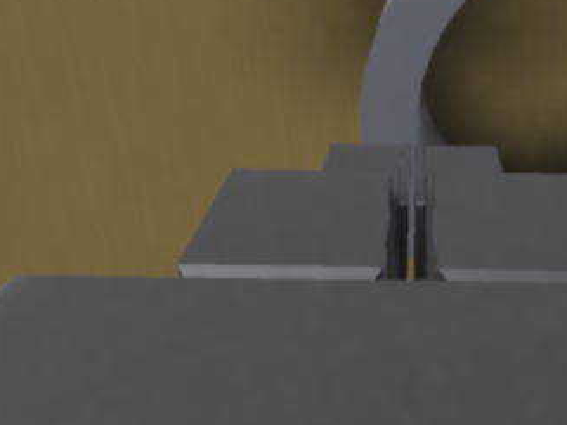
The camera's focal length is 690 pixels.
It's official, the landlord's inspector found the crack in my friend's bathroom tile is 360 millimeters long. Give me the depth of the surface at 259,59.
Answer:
182 millimeters from the camera.
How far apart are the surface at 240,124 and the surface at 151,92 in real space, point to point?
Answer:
Around 24 millimeters, point to point.
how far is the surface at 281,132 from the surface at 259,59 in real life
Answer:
Straight line: 21 millimeters.
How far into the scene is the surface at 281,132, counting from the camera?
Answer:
Its depth is about 190 millimeters.
